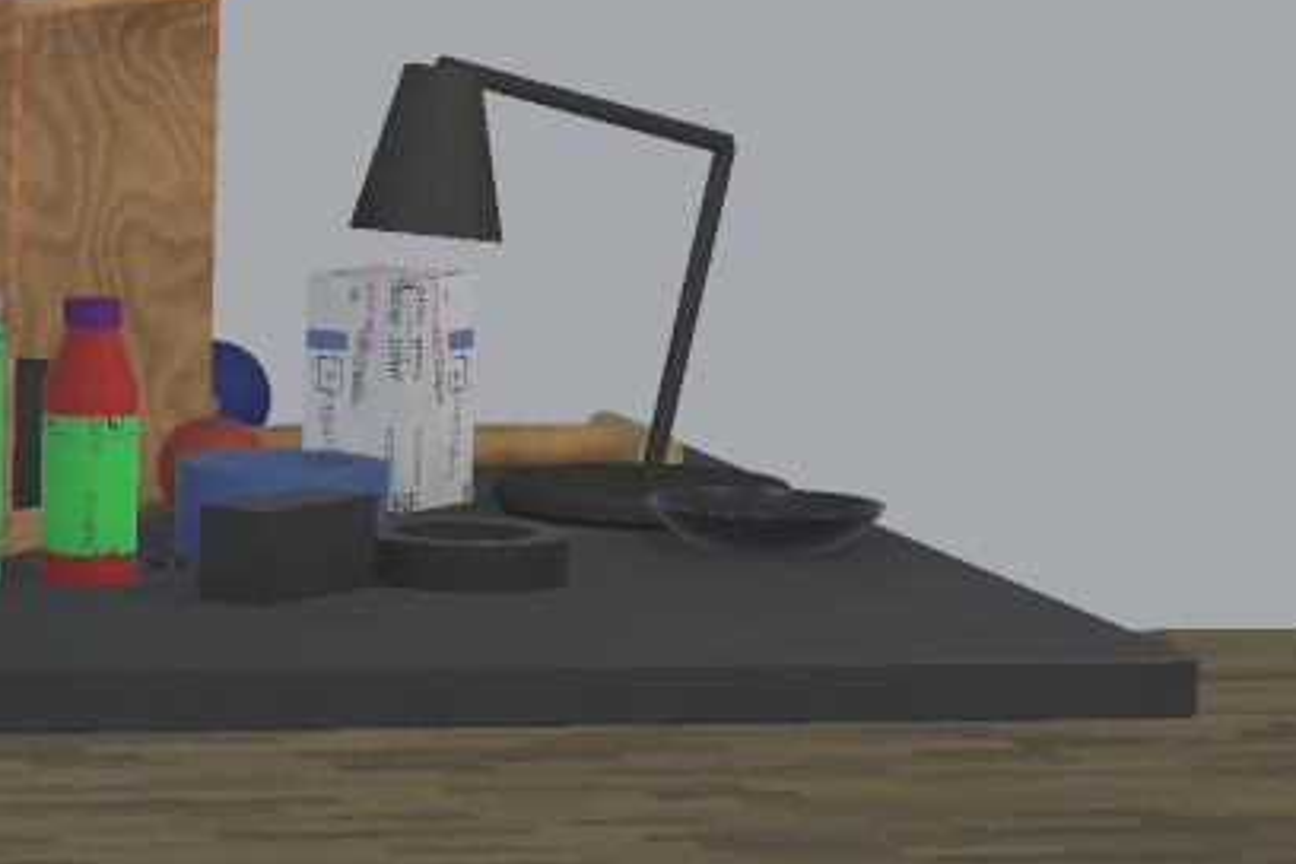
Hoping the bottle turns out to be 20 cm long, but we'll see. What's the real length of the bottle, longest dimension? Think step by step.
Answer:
Depth ≈ 354.0 cm
Edge pixels: (87, 583), (93, 297)
Span in the image = √((93 - 87)² + (583 - 297)²) = 286 px
Focal length ≈ 7020 px
True span = depth · span in the image / focal length = 354.0 · 286 / 7020 = 14.4 cm
